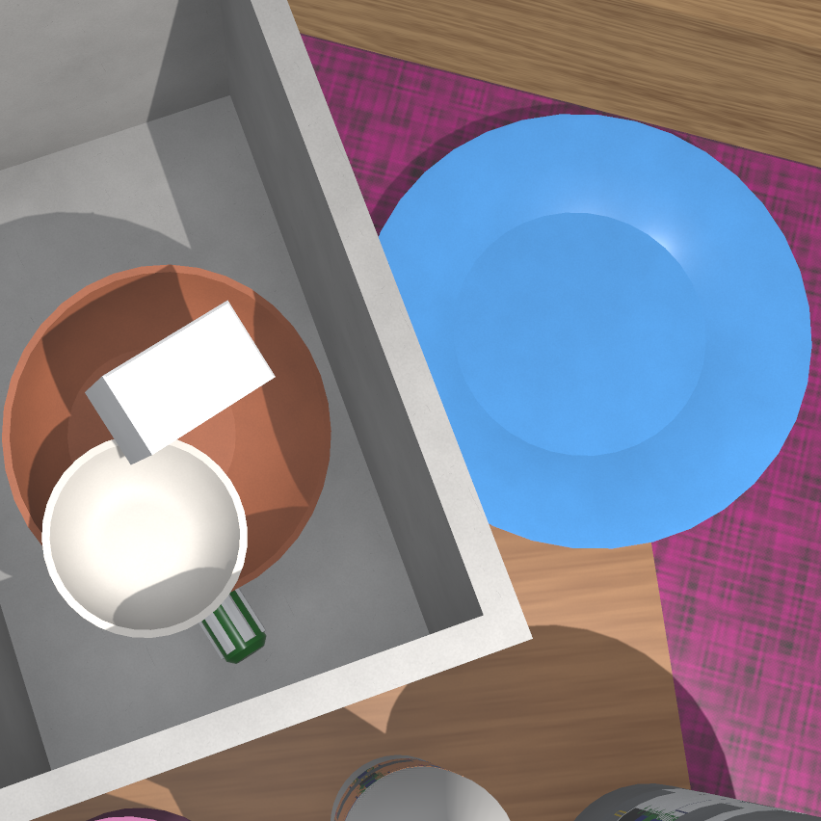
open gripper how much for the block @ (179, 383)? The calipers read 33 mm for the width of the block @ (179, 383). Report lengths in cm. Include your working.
Real span ≈ 3.3 cm (given)
Answer: 3.3 cm
